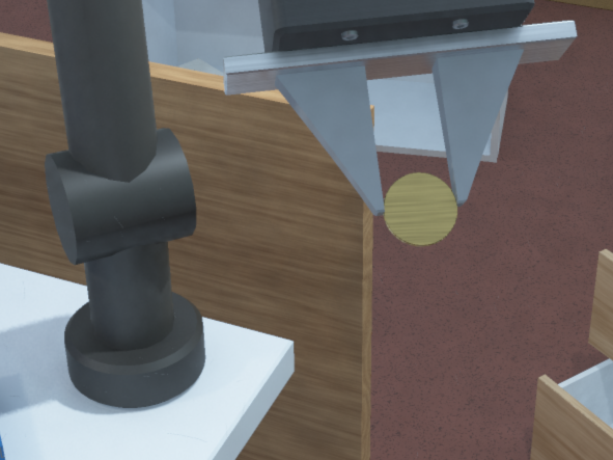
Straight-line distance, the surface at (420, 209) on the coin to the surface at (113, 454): 47.3 cm.
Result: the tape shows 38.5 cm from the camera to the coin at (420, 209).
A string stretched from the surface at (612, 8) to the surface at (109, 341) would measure 219.5 cm.
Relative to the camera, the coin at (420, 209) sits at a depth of 38.5 cm.
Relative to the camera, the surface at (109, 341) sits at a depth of 79.4 cm.
